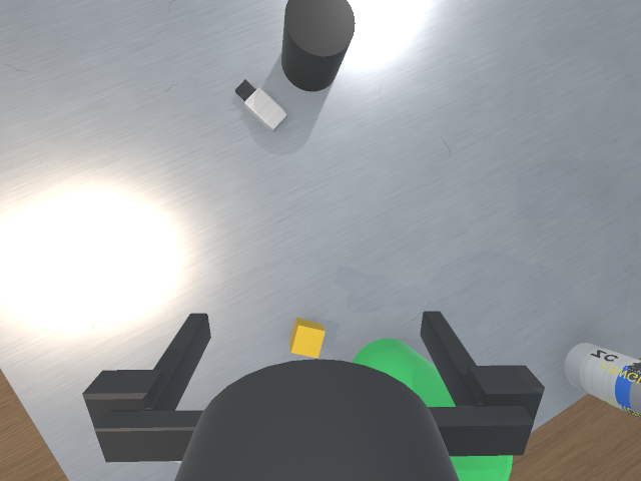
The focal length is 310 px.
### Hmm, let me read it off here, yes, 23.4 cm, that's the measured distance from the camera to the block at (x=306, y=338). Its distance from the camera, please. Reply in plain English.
It's 23.4 cm.

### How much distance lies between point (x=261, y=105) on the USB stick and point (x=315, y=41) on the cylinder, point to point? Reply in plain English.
It comes to 6.1 cm.

